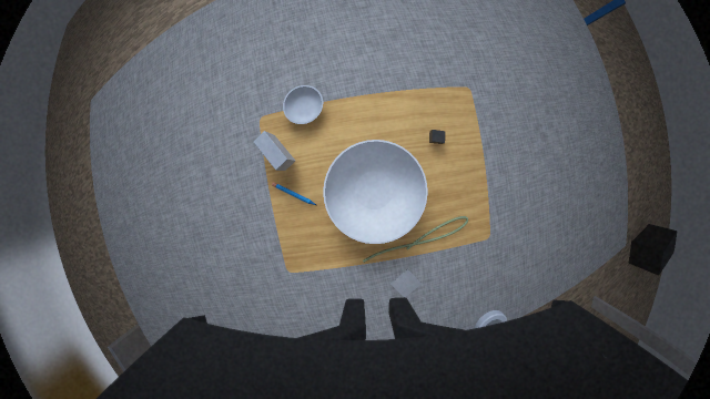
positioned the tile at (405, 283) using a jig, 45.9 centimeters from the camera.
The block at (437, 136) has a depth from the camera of 41.1 centimeters.
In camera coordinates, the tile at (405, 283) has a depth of 45.9 centimeters.
